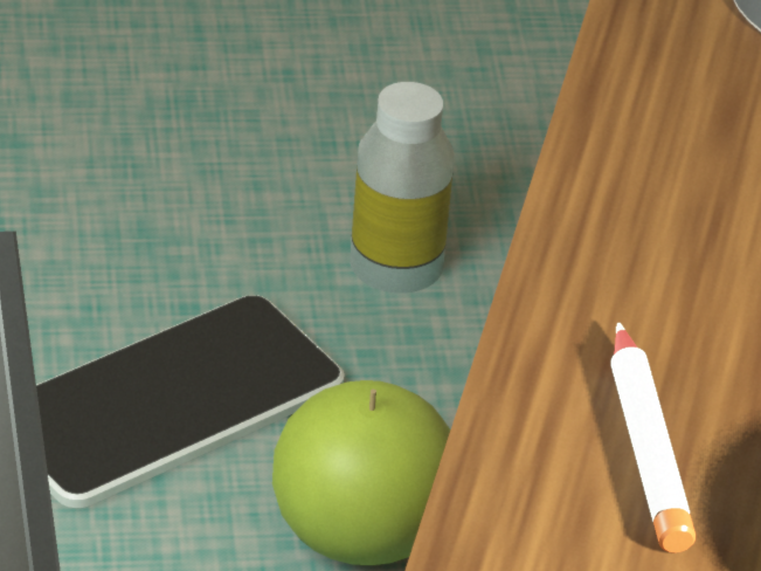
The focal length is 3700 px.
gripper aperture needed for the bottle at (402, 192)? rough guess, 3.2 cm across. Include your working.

Depth ~ 172.6 cm
Endpoints: (355, 183), (450, 191)
Span in pixels = sqrt((450 - 355)**2 + (191 - 183)**2) = 95 px
Physical span = depth * span in pixels / focal length = 172.6 * 95 / 3700 = 4.4 cm
